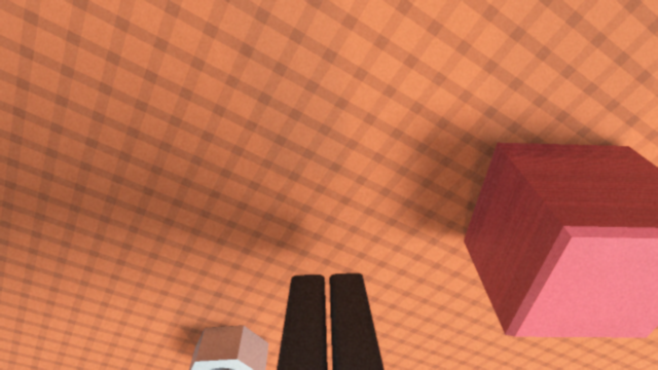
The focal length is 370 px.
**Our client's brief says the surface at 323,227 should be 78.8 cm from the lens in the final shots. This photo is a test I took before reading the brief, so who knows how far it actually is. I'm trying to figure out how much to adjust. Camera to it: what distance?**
The camera is separated from the surface at 323,227 by 11.2 cm.

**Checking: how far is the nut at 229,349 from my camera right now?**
The camera is separated from the nut at 229,349 by 13.2 cm.

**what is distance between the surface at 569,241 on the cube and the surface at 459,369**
Taking depth into account, the surface at 569,241 on the cube and the surface at 459,369 are 11.7 cm apart.

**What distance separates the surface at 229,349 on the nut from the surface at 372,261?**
Taking depth into account, the surface at 229,349 on the nut and the surface at 372,261 are 6.1 cm apart.

